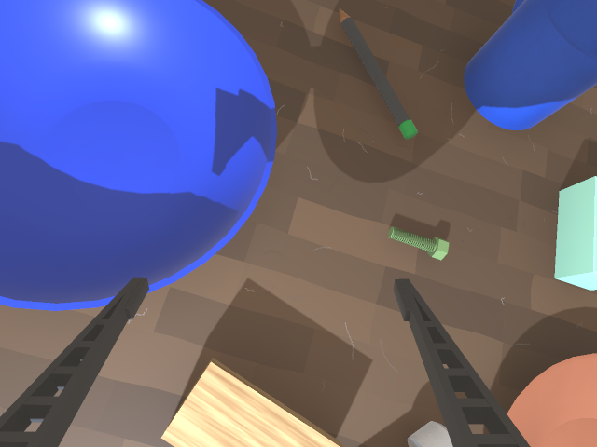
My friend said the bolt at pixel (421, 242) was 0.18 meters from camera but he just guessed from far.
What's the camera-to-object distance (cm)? 24.5 centimeters.
